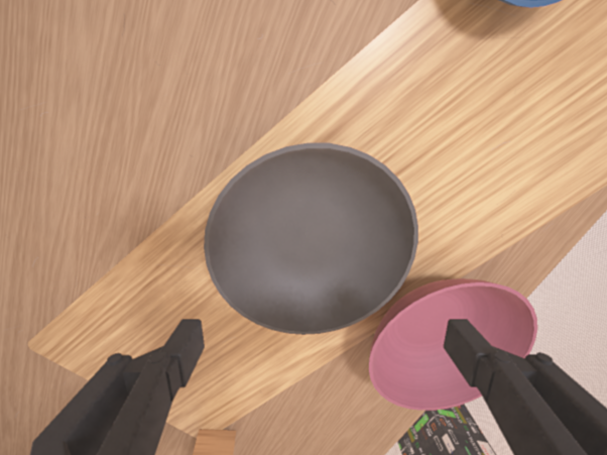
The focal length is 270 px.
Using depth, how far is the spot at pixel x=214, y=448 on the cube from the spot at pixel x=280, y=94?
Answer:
35.4 centimetres
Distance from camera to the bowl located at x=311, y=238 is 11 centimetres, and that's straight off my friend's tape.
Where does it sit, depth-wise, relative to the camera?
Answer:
11 centimetres
